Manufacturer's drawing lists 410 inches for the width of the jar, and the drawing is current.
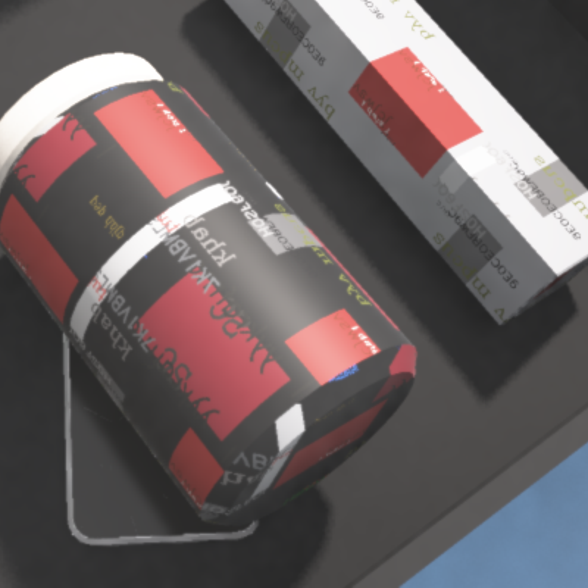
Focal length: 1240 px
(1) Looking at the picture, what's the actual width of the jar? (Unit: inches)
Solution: That 410 inches doesn't fit this picture. I'd estimate 3.3 inches.
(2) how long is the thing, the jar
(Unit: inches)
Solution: 6.4 inches.
